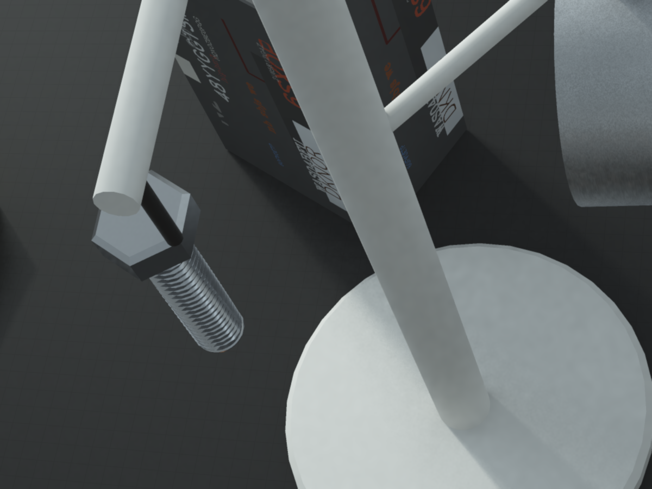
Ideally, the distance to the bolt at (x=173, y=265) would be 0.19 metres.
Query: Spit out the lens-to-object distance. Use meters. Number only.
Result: 0.298
